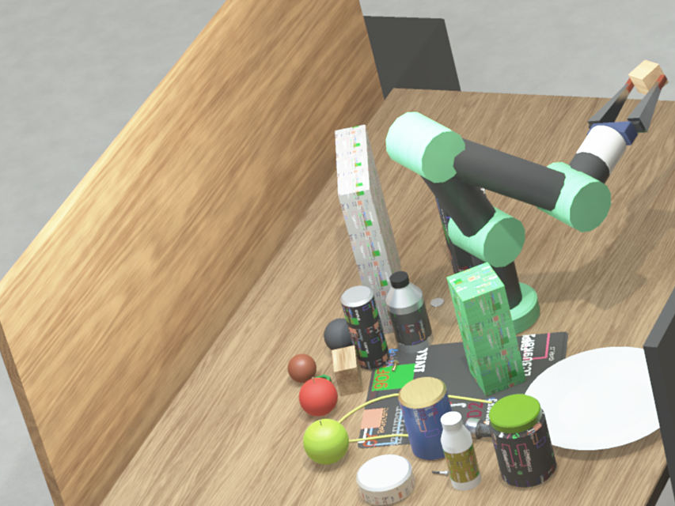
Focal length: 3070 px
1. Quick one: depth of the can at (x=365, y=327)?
~4.82 m
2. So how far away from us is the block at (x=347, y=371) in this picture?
~4.81 m
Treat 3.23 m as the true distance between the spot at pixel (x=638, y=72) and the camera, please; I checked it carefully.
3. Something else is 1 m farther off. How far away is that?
4.23 m
